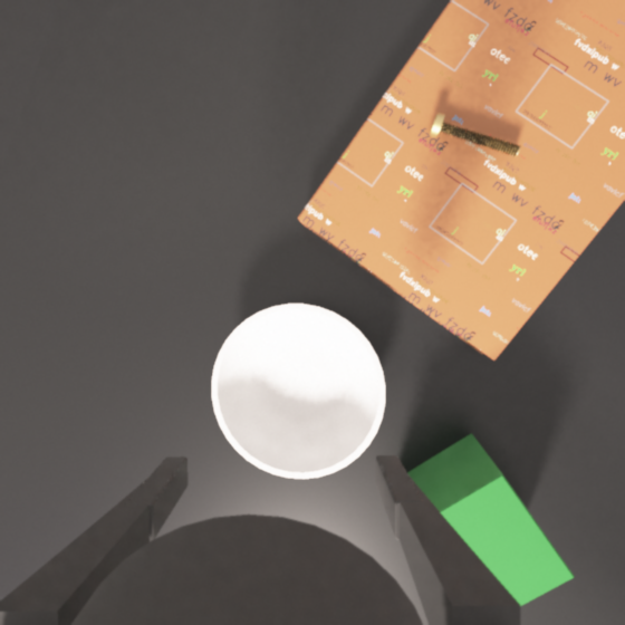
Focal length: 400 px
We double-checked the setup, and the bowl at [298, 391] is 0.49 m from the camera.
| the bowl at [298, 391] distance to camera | 0.49 m |
